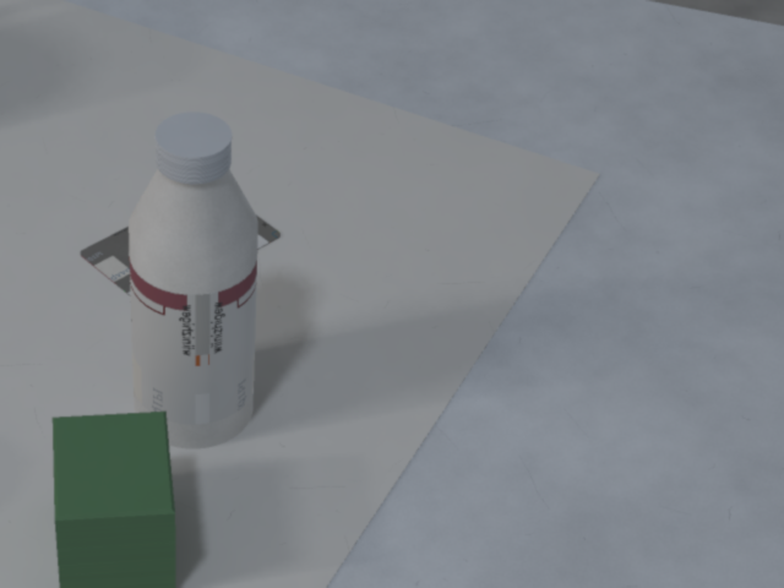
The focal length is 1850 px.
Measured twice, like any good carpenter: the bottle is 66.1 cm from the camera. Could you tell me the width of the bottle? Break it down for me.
Distance from the camera = 66.1 cm, as given
Endpoints: (130, 280), (256, 280)
Span in pixels = 256 - 130 = 126 px
True span = distance from the camera * span in pixels / focal length = 66.1 * 126 / 1850 = 4.5 cm
